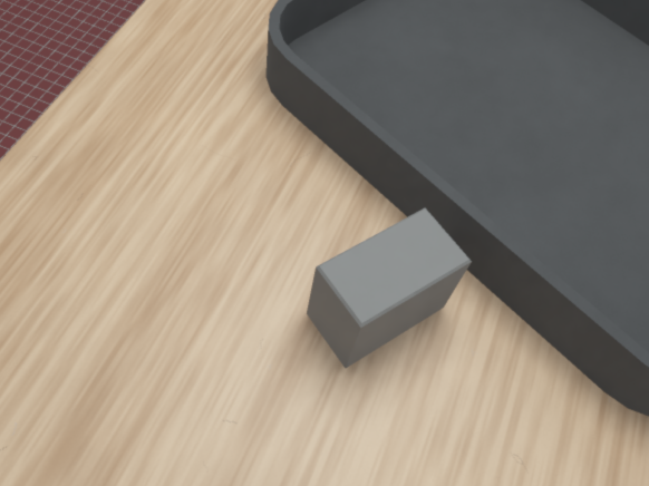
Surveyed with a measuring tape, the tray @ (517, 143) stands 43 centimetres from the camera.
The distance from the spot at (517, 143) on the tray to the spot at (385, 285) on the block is 18 centimetres.
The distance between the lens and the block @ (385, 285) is 31 centimetres.
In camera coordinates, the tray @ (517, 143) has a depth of 43 centimetres.
